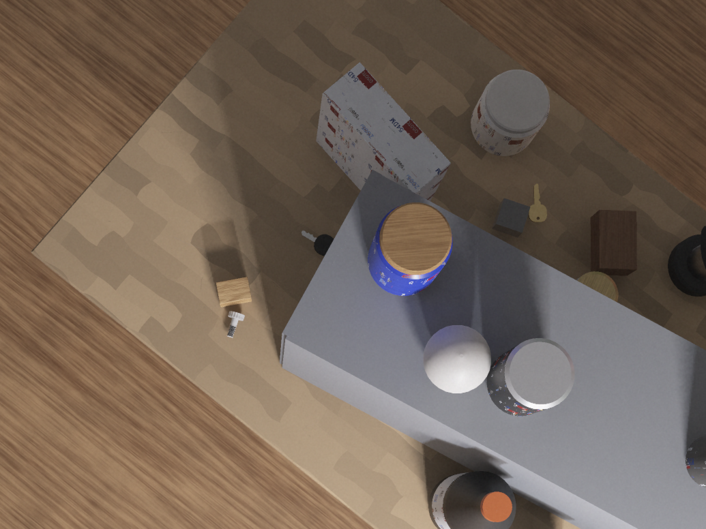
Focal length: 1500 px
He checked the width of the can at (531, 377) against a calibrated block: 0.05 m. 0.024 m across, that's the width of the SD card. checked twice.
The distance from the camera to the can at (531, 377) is 1.09 m.
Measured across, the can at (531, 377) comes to 0.05 m.
